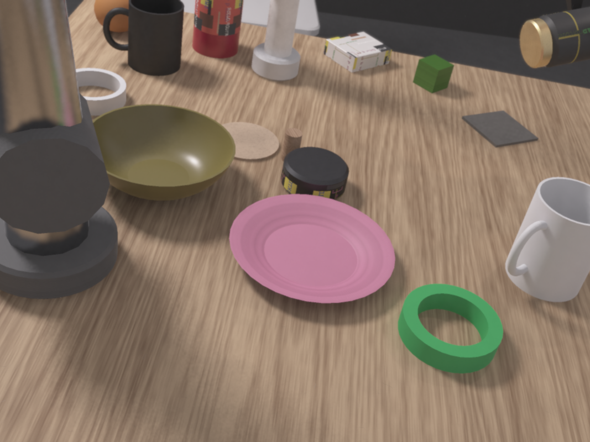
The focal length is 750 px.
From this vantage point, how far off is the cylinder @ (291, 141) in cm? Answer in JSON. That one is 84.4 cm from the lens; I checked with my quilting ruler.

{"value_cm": 84.4}

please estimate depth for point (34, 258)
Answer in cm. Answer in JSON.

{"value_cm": 63.4}

